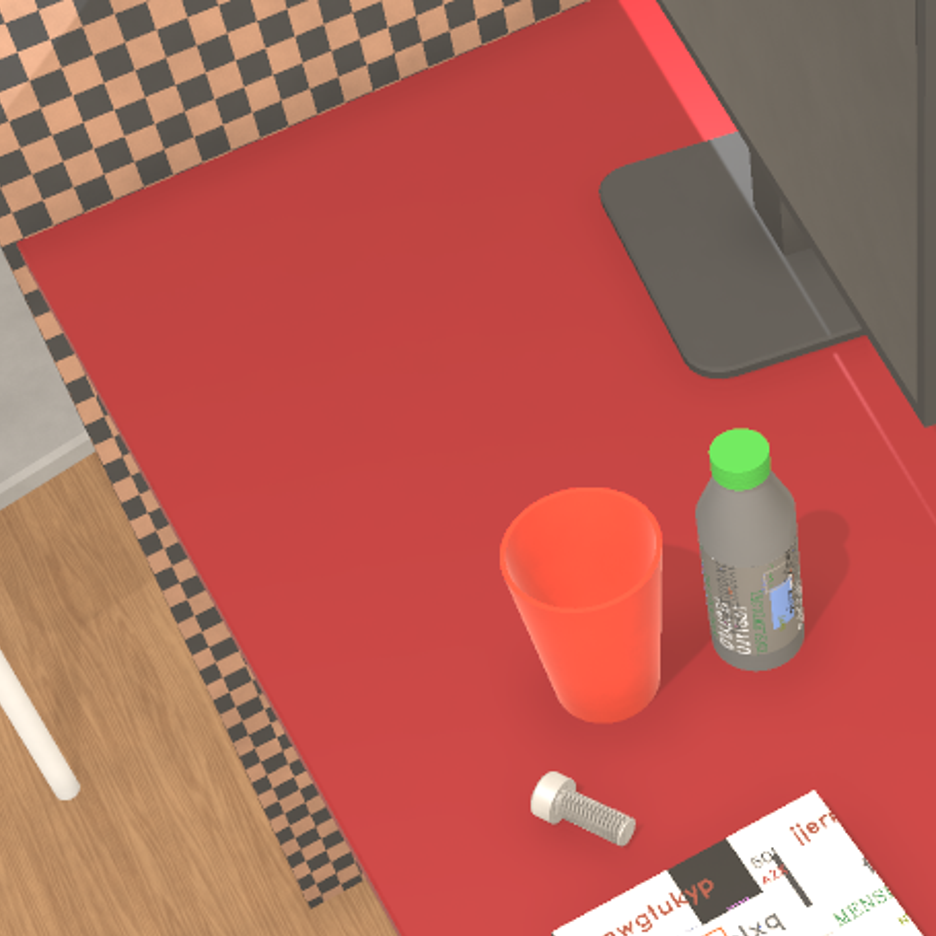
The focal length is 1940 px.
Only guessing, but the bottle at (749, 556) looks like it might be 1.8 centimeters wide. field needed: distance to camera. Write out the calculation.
True size ≈ 5.0 cm
Opposite edges: (701, 553), (797, 545)
Apparent size = √((797 − 701)² + (553 − 545)²) = 96 px
Distance from the camera = focal length × true size / apparent size = 1940 × 5.0 / 96 = 101.0 cm
